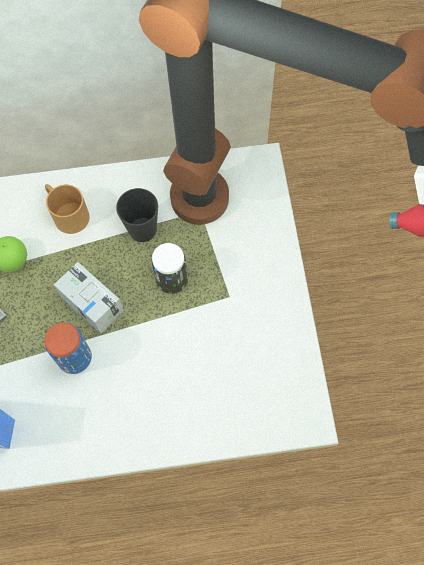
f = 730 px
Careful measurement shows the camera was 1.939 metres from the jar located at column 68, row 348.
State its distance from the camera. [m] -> 1.939 metres
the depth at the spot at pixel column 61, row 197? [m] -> 2.26 metres
